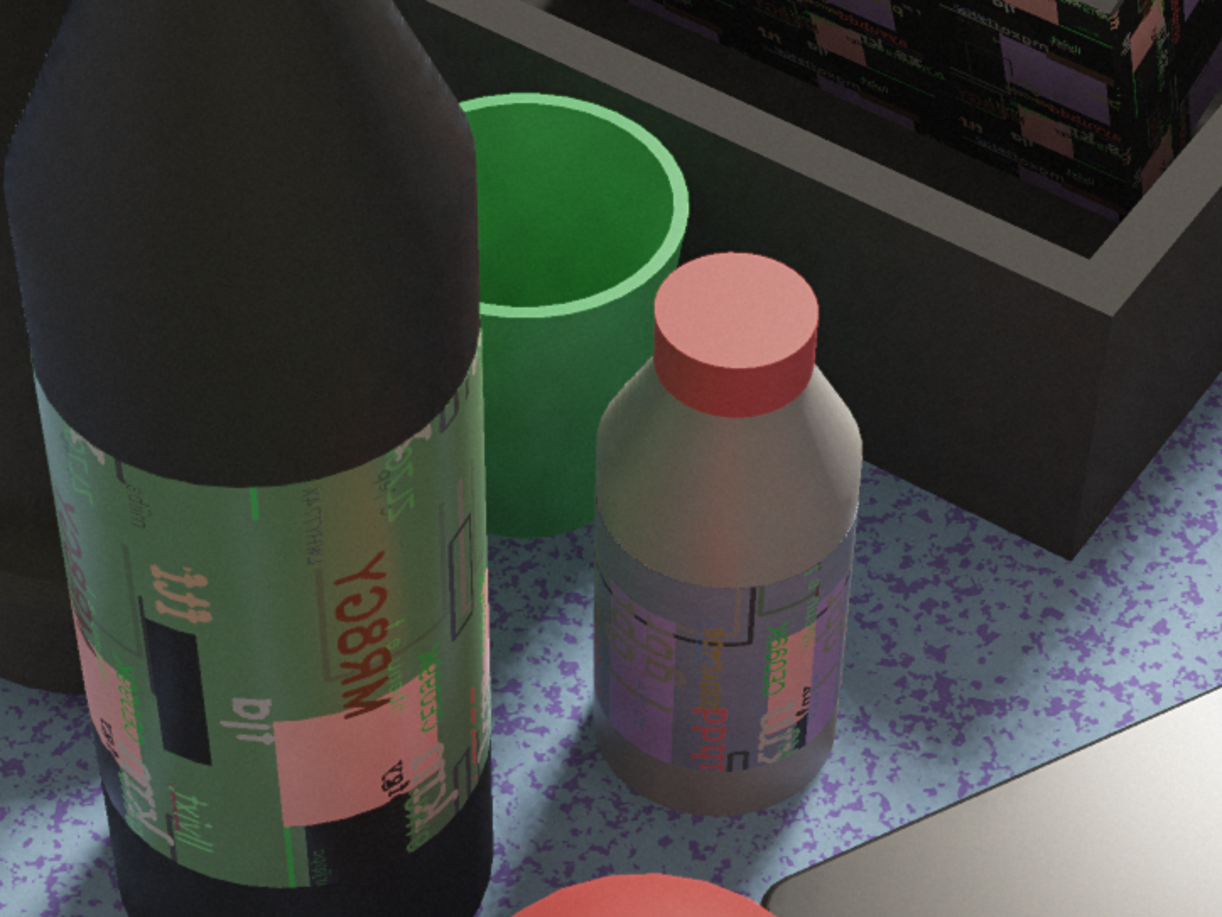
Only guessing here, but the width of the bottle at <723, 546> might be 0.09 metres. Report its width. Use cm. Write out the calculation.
Depth ≈ 66.5 cm
Edges: (595, 530), (855, 538)
Span in pixels = √((855 − 595)² + (538 − 530)²) = 260 px
Focal length ≈ 3480 px
Actual span = depth × span in pixels ÷ focal length = 66.5 × 260 ÷ 3480 = 5.0 cm
